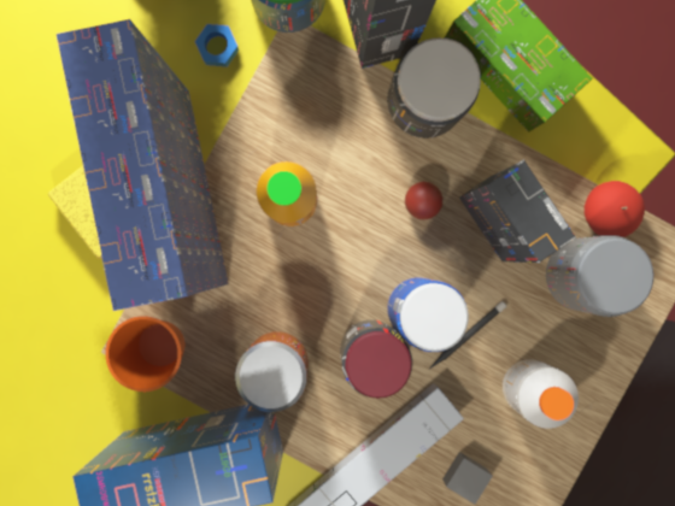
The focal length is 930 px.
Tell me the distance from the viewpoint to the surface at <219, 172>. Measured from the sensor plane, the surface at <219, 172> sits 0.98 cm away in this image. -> Roughly 0.982 meters. The 0.98 cm figure must have the wrong number or unit.
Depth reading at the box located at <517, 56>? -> 0.913 meters
